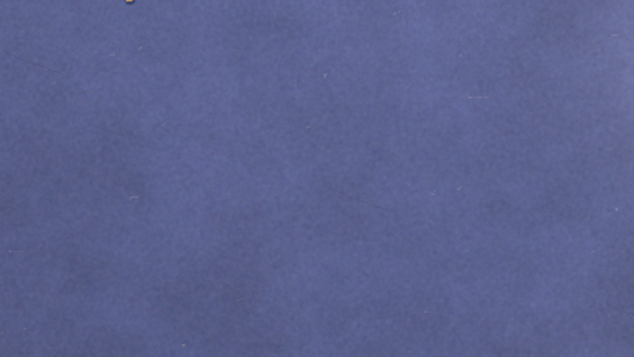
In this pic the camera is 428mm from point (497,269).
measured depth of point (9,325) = 415mm
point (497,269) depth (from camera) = 428mm
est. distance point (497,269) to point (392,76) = 144mm
